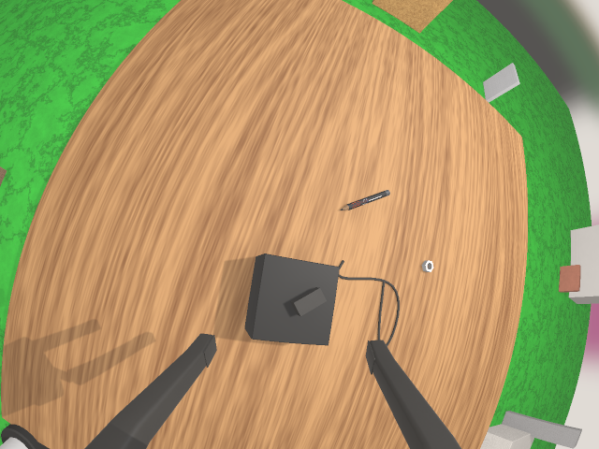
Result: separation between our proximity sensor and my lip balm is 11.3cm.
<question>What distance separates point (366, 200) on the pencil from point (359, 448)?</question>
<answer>about 43.8cm</answer>
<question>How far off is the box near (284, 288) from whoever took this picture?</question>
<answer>about 31.4cm</answer>
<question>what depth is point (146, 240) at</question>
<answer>about 33.2cm</answer>
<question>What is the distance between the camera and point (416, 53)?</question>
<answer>about 58.6cm</answer>
